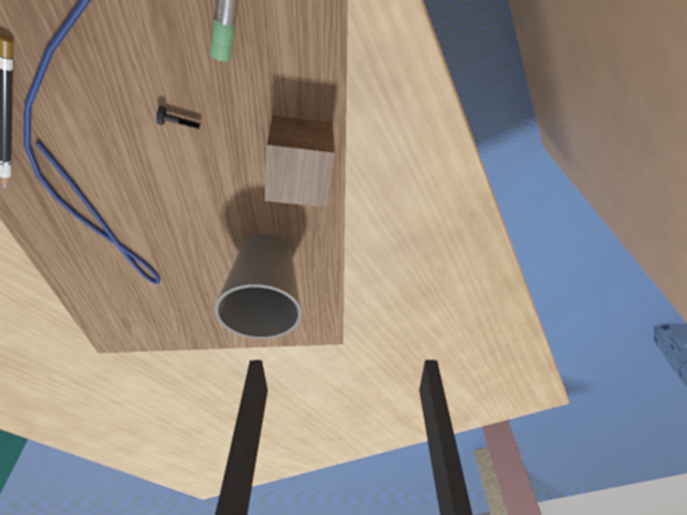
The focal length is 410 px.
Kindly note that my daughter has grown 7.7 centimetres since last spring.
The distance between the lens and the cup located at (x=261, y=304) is 43.2 centimetres.
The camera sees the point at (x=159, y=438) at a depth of 74.9 centimetres.
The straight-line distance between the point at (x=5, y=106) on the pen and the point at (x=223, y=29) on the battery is 18.6 centimetres.
